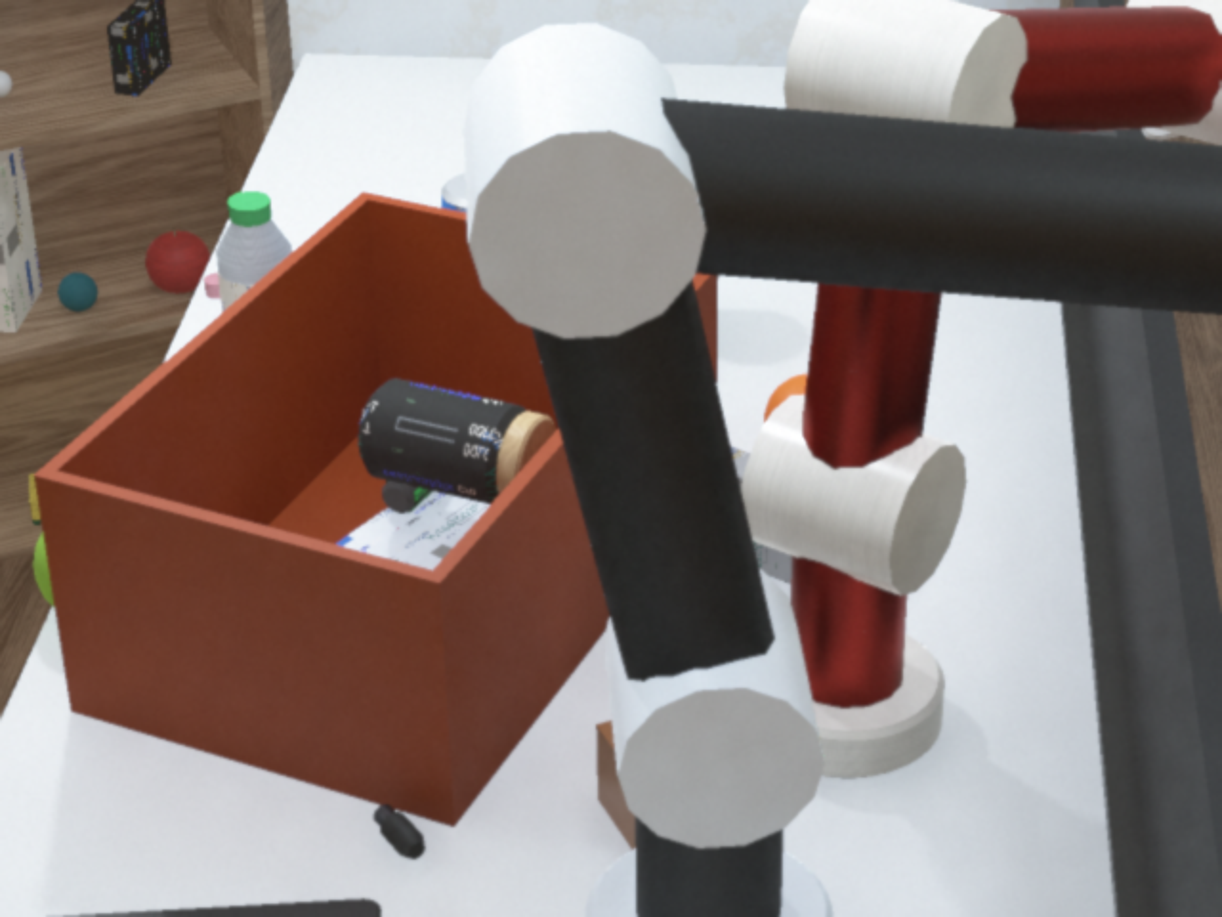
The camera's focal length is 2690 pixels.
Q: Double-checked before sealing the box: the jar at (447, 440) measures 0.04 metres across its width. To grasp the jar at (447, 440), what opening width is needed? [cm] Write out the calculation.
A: Real size ≈ 4.0 cm, as given
There's nothing to calculate: the width is 4.0 cm.
